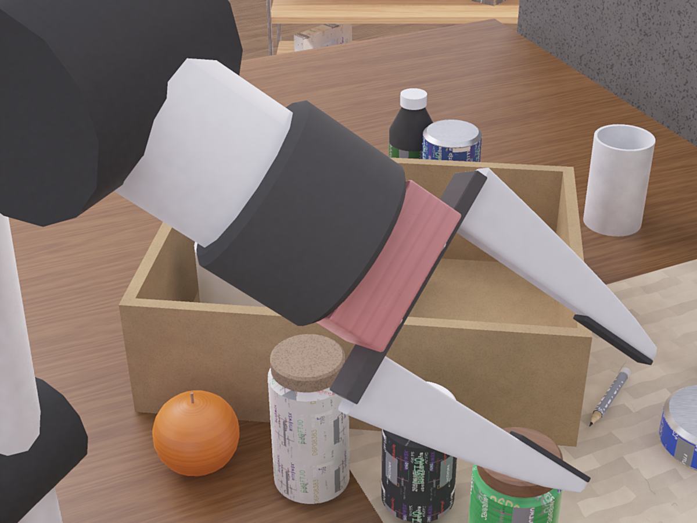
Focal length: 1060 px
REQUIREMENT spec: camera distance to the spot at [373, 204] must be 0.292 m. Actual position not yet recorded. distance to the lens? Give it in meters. 0.383
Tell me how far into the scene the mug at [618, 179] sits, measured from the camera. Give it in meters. 1.192
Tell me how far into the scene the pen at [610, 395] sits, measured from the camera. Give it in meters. 0.978
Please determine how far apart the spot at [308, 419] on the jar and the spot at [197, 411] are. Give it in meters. 0.109
